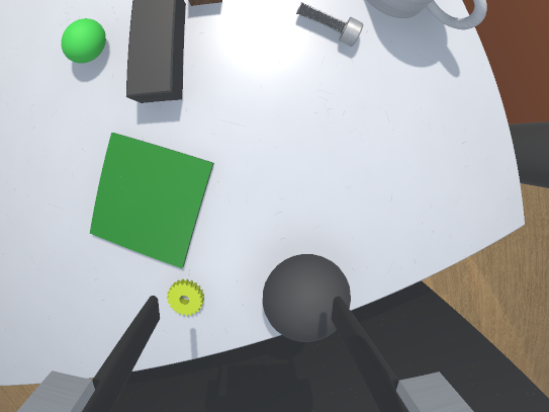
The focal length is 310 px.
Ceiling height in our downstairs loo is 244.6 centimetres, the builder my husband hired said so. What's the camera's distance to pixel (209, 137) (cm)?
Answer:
23.4 centimetres
